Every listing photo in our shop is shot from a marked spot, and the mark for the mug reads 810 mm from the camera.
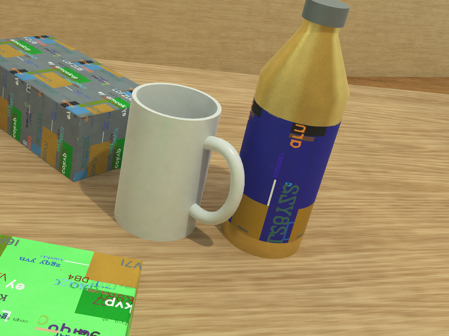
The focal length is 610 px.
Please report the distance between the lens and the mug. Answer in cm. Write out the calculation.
Distance: about 81.0 cm (as stated)
There's nothing to calculate: the depth is 81.0 cm.
